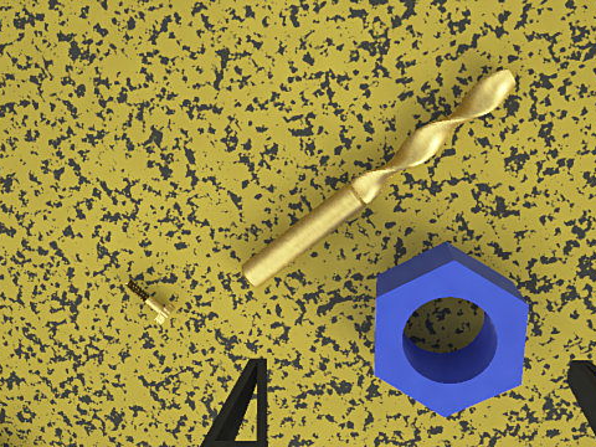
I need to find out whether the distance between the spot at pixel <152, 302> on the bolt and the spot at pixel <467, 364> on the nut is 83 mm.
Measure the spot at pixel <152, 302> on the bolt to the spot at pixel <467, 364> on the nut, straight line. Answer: It comes to 94 mm.
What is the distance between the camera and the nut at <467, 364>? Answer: 185 mm.
